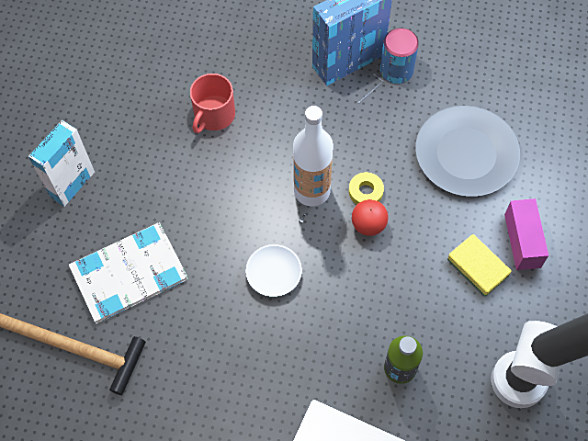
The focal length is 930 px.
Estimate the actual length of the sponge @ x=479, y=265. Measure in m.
0.11 m
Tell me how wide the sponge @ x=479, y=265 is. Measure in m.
0.08 m
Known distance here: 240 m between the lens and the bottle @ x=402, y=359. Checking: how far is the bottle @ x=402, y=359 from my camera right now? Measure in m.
240 m can't be right. It looks like about 1.66 m.
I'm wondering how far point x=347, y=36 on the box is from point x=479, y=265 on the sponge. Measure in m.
0.54 m
